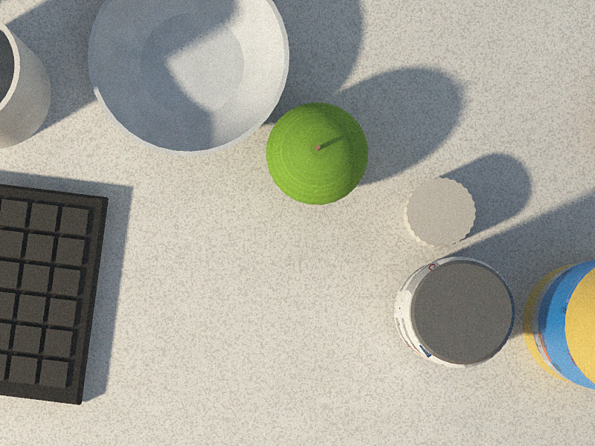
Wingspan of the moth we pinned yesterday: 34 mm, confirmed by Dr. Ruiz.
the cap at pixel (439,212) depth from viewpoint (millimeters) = 925
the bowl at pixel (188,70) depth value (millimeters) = 953
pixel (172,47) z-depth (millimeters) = 954
